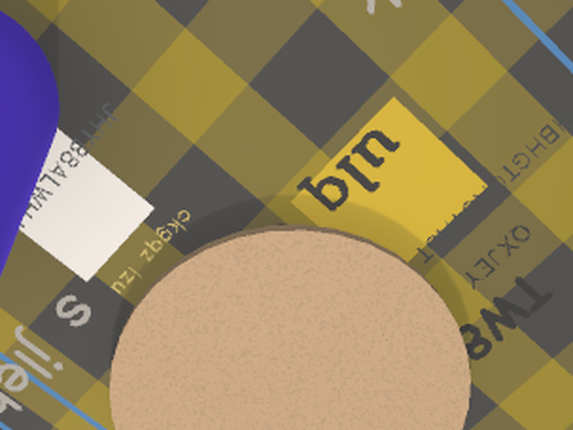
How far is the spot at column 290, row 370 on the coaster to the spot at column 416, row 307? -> About 3.7cm apart.
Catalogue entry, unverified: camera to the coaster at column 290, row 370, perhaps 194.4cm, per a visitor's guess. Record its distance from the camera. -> 19.7cm or so.
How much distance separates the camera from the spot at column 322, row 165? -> I'd say 18.3cm.
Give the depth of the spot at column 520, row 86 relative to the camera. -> 17.9cm, roughly.
